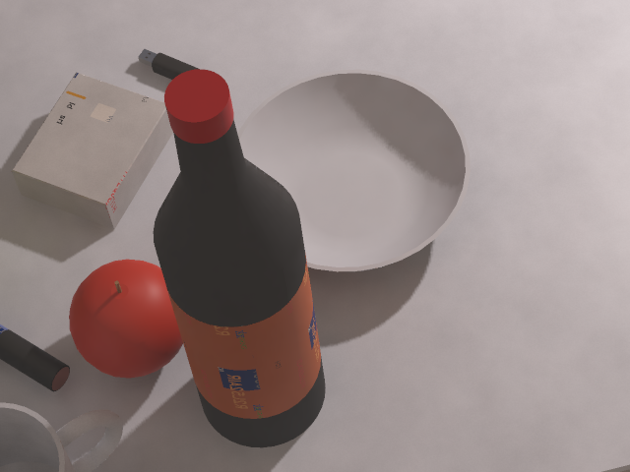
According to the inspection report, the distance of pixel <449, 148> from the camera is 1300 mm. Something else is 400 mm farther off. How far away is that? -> 1700 mm
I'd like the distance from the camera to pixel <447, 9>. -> ~1410 mm
